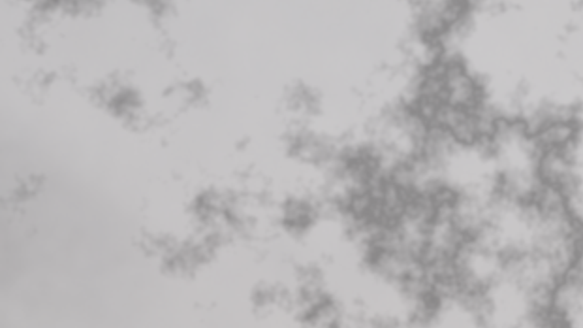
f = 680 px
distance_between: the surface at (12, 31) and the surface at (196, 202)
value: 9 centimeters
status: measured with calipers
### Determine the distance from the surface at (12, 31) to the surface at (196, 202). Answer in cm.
9

